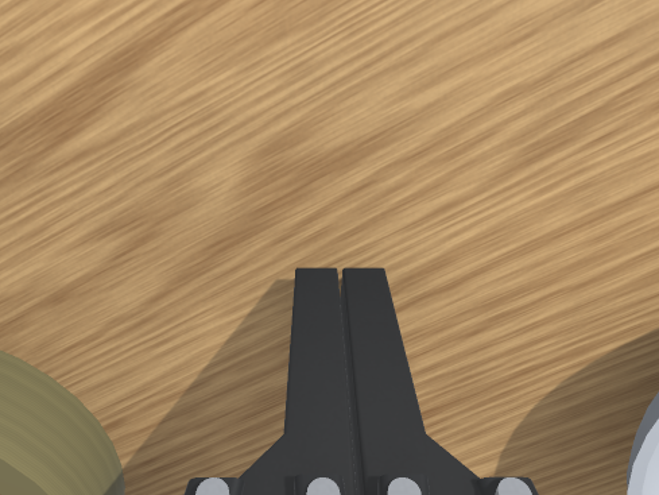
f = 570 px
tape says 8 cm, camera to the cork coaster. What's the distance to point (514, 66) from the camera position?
10.3 cm

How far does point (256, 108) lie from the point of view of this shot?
10.4 cm

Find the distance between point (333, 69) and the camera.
10.1 cm

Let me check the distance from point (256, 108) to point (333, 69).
1.6 cm

